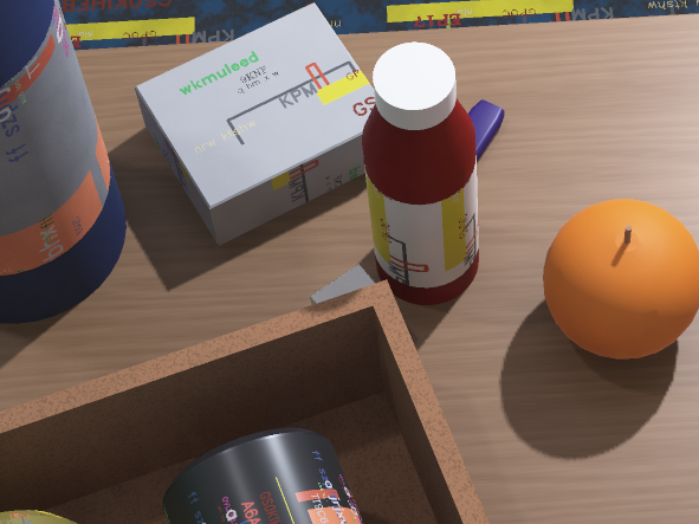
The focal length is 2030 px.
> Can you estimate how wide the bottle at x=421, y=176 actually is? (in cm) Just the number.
4.2
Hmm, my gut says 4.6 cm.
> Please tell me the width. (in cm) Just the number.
4.2
